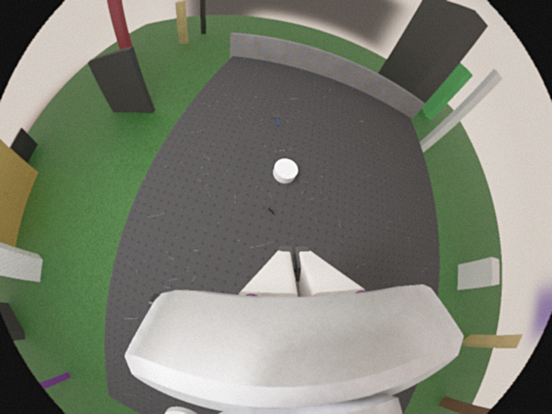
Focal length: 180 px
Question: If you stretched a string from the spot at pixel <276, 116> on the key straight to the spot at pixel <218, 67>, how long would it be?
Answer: 165.3 centimeters

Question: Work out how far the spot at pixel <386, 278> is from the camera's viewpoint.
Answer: 33.9 centimeters

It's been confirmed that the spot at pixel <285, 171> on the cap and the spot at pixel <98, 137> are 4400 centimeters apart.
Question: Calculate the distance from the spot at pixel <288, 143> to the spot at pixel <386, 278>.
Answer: 38.7 centimeters

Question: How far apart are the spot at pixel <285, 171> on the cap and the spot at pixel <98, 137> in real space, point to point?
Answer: I think there's been a mix-up: it looks like 172.8 centimeters, not 4400 centimeters.

